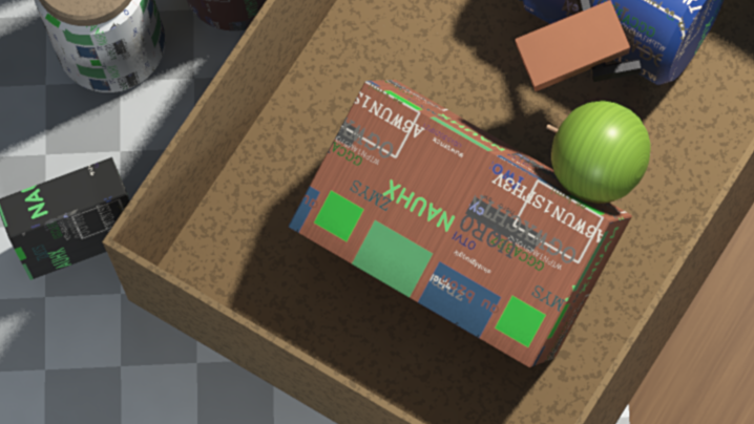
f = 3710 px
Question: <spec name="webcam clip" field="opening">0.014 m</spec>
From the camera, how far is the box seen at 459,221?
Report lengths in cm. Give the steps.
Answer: Physical size ≈ 18.0 cm
Edges: (330, 148), (588, 295)
Size in the image = √((588 - 330)² + (295 - 148)²) = 297 px
Distance = focal length · physical size / size in the image = 3710 · 18.0 / 297 = 224.8 cm
